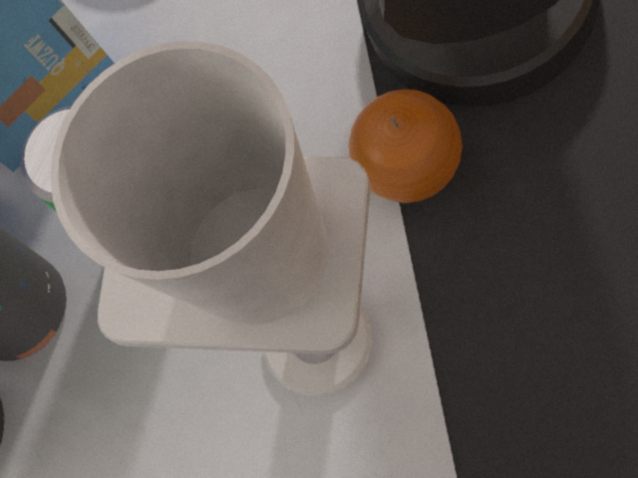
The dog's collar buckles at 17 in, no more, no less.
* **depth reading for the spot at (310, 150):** 30 in
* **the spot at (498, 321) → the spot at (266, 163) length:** 8 in
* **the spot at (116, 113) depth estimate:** 20 in
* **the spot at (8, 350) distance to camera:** 30 in
